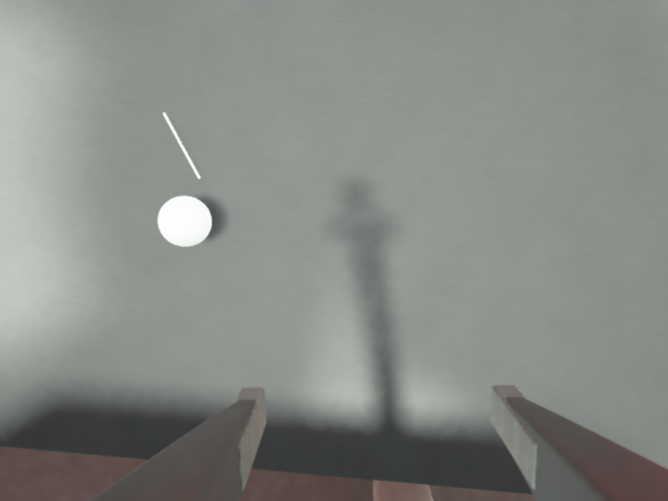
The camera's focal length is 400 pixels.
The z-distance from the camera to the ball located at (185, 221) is 16.9 inches.
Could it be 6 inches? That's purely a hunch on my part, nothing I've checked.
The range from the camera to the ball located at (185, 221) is 16.9 inches.
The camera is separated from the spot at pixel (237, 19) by 17.7 inches.
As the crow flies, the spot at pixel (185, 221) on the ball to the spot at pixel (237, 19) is 9.2 inches.
